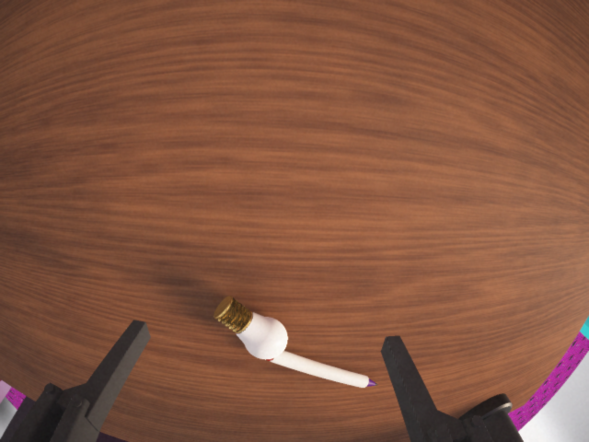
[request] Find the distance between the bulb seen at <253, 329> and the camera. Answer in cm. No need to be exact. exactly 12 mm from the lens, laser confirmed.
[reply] That 12 mm doesn't fit this picture. I'd estimate 12 centimetres.
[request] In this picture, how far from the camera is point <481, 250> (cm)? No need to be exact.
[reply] Around 13 centimetres.
